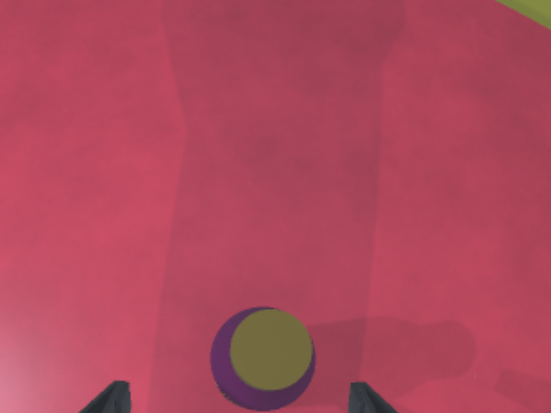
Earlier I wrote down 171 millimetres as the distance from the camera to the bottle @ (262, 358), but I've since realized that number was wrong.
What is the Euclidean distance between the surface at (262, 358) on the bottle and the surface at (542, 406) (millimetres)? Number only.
246
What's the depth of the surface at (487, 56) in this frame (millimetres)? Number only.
413
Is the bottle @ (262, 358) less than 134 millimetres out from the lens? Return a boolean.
False
